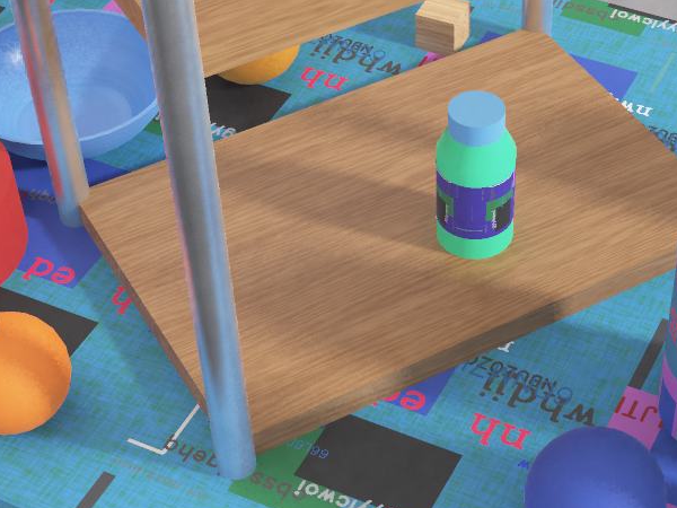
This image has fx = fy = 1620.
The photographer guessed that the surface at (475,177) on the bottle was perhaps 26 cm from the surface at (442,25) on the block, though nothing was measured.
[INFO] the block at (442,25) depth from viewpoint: 103.1 cm
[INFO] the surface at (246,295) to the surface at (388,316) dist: 7.9 cm
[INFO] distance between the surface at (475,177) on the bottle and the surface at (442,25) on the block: 21.2 cm
